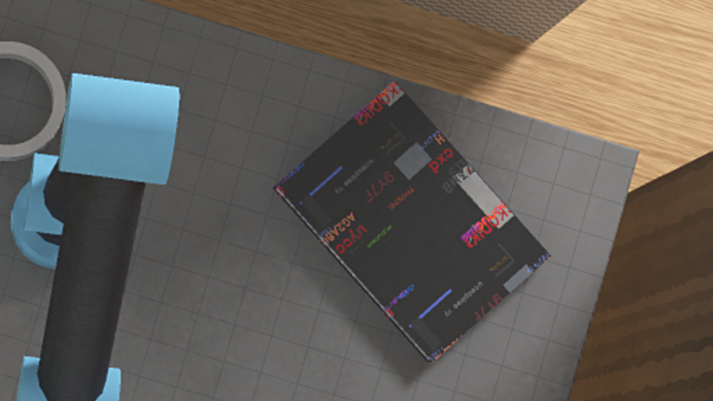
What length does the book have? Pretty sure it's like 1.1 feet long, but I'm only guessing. 0.6 feet end to end.
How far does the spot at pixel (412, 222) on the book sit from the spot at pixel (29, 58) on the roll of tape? I get 1.1 feet.
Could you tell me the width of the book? Just about 0.4 feet.
